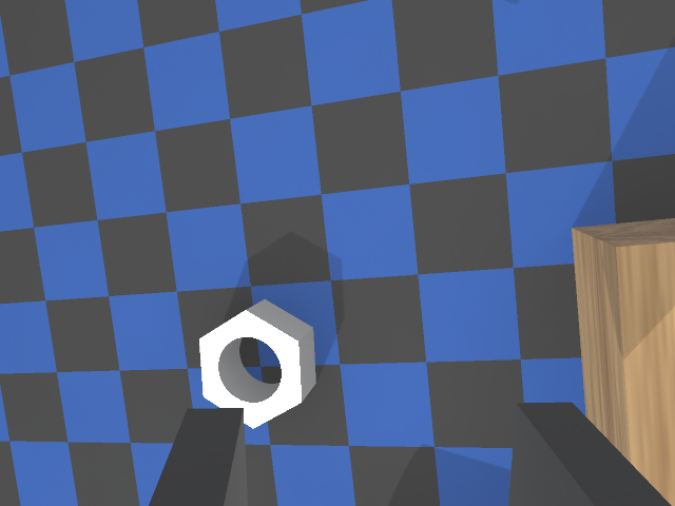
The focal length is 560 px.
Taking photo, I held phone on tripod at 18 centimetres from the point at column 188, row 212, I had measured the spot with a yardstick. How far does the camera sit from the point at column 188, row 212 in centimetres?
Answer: 18 cm
